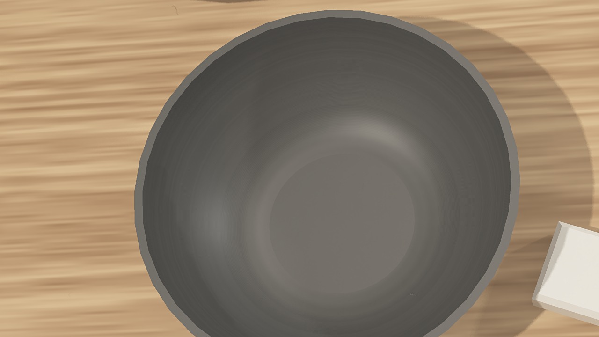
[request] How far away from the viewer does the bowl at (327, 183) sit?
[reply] In camera coordinates, the bowl at (327, 183) has a depth of 22.9 inches.
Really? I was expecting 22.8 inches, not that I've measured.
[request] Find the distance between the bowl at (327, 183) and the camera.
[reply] The bowl at (327, 183) is at a depth of 22.9 inches.
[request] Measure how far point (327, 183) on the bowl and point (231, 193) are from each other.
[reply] As the crow flies, point (327, 183) on the bowl to point (231, 193) is 1.4 inches.
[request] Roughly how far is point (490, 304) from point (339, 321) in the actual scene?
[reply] Going straight from point (490, 304) to point (339, 321) covers 2.1 inches.
